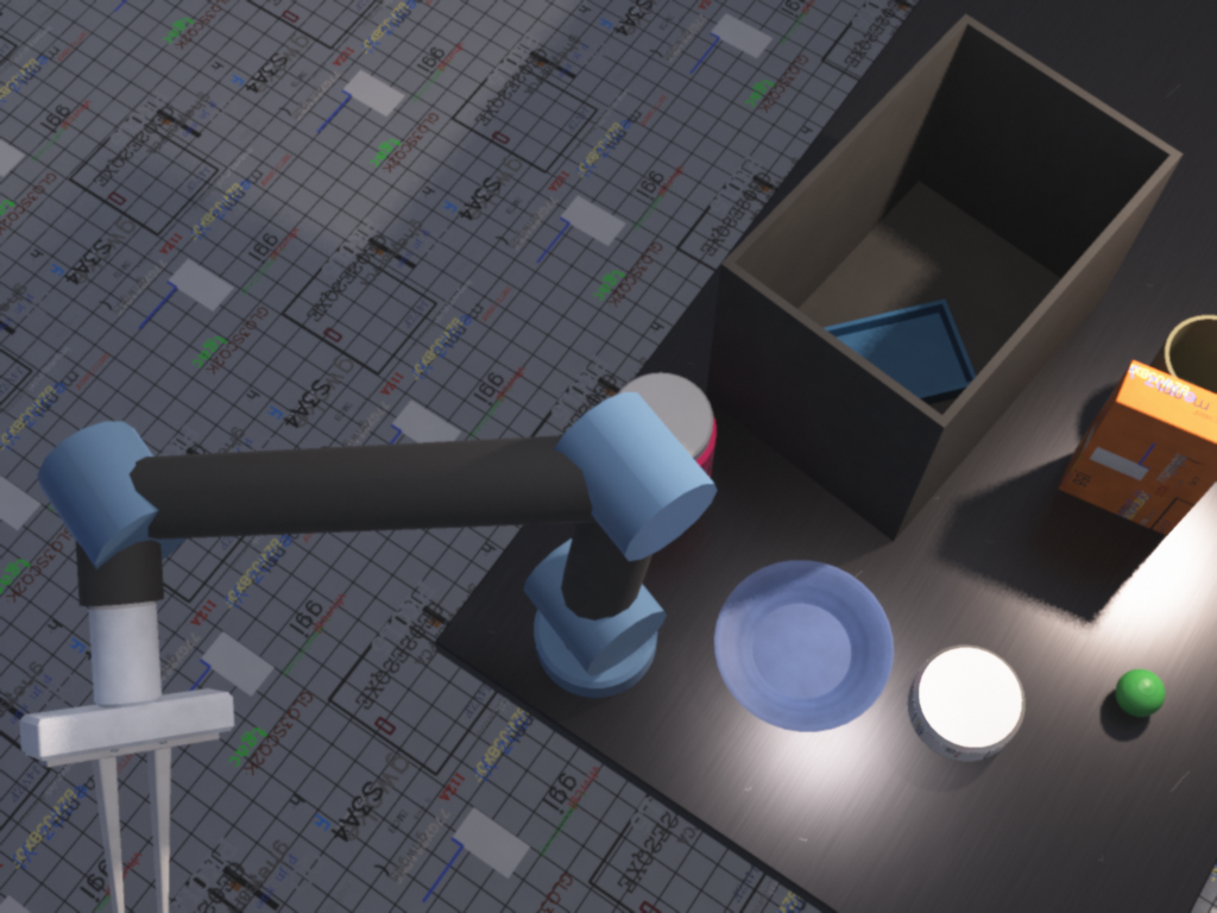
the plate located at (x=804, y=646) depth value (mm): 1255
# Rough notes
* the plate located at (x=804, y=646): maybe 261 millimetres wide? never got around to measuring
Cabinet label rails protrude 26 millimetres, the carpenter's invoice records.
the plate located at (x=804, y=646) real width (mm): 140
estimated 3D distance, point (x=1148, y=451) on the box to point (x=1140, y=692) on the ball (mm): 184
